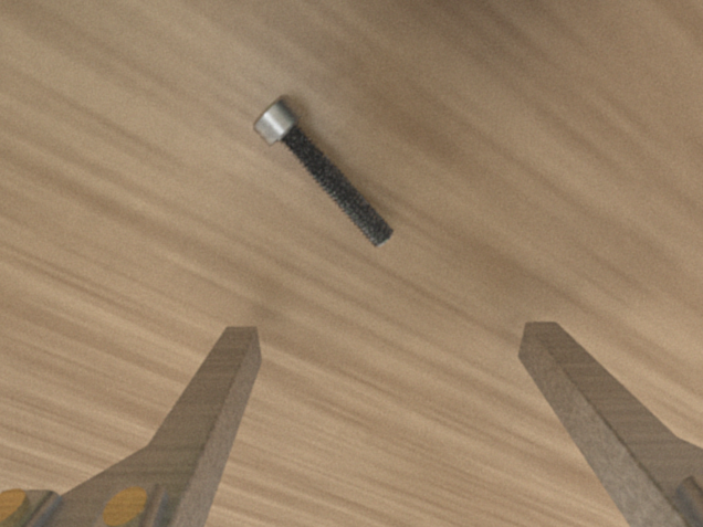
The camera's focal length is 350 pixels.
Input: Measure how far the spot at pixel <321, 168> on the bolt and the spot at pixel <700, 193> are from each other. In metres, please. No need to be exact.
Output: 0.08 metres.
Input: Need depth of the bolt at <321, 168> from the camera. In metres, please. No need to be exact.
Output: 0.07 metres.
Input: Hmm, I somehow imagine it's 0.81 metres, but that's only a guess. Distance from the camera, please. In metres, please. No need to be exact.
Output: 0.07 metres.
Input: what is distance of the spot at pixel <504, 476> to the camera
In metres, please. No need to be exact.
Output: 0.13 metres.
